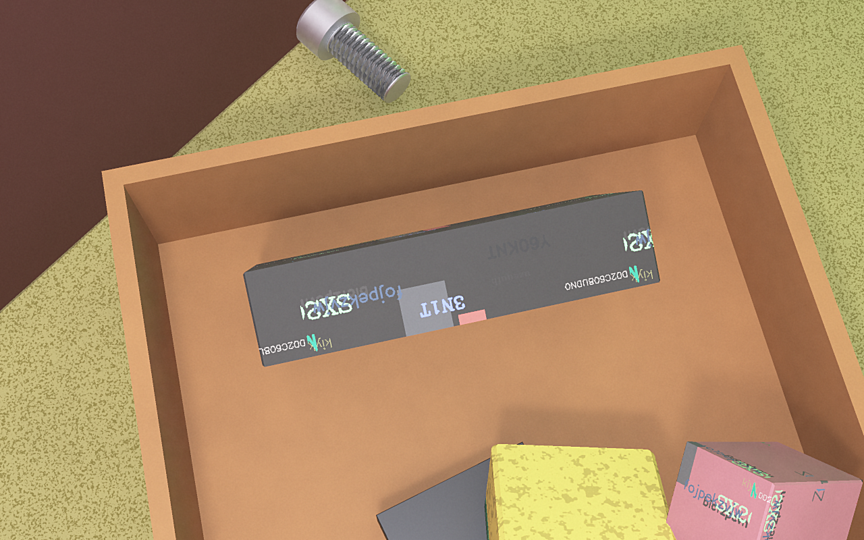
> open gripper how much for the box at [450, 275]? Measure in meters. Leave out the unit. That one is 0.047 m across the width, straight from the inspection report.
0.047
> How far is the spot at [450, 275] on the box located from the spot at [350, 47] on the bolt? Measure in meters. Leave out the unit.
0.197
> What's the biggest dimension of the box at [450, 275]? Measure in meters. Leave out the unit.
0.19
